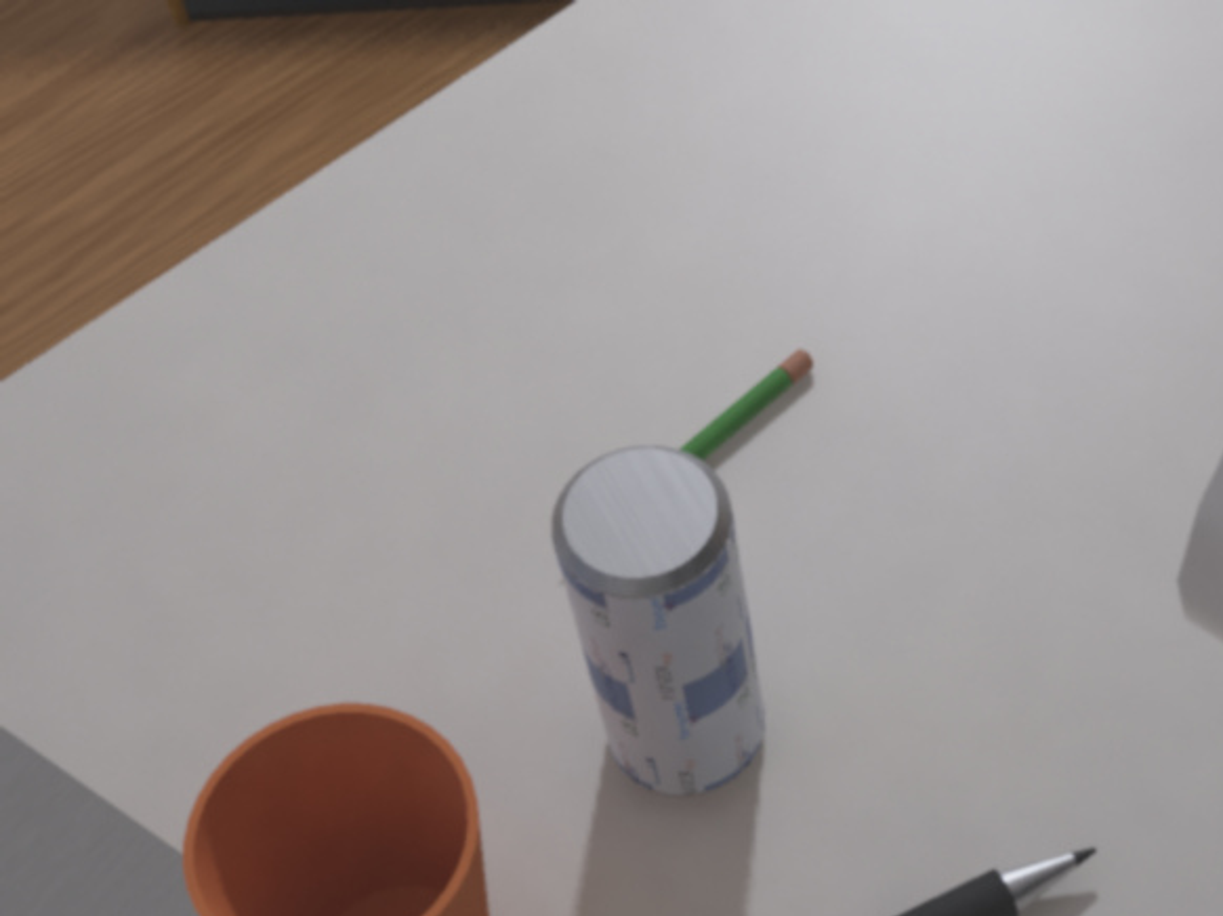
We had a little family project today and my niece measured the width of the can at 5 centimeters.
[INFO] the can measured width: 5 centimeters
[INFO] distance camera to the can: 69.4 centimeters
